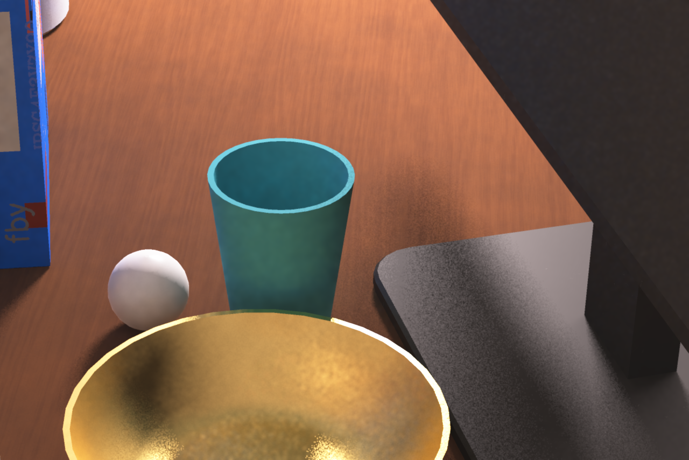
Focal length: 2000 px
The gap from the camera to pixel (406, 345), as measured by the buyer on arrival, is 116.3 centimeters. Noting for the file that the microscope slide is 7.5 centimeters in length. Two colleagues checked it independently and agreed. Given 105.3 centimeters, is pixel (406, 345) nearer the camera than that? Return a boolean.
false
